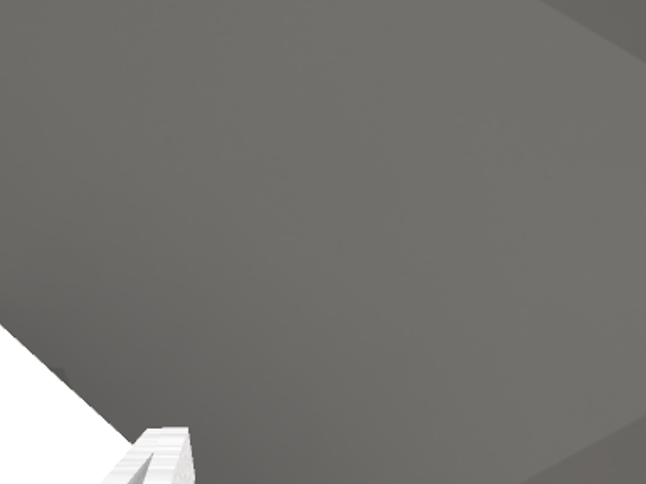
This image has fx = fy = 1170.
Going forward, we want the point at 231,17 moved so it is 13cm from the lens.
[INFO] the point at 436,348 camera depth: 15cm
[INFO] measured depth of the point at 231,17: 15cm
